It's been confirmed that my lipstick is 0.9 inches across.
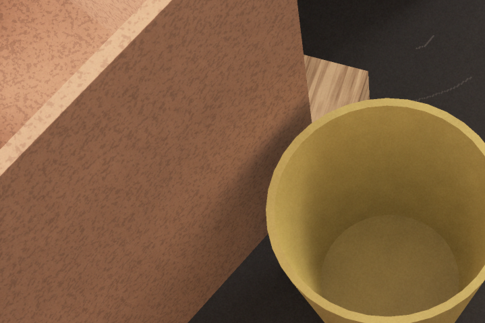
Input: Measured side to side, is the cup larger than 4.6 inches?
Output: no
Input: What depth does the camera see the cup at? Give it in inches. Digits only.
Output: 27.8
